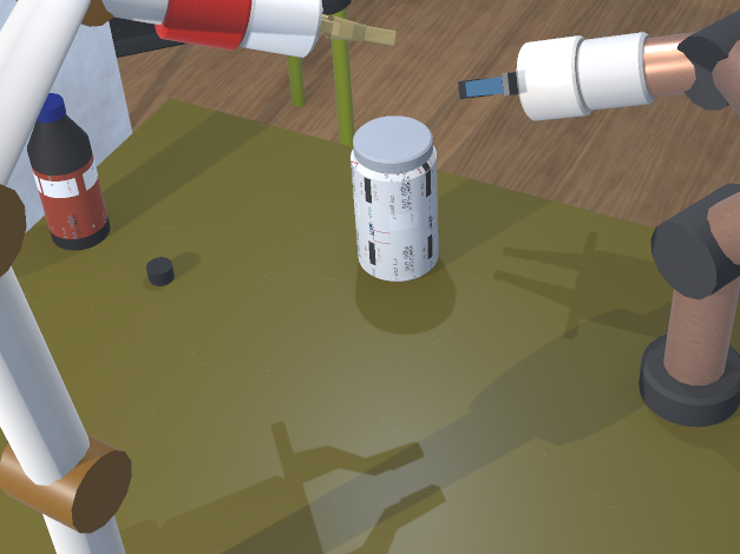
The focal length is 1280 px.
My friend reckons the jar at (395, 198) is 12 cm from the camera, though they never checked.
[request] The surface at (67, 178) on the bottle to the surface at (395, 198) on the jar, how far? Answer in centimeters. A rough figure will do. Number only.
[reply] 32
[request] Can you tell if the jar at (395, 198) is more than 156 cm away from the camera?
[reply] Nope.
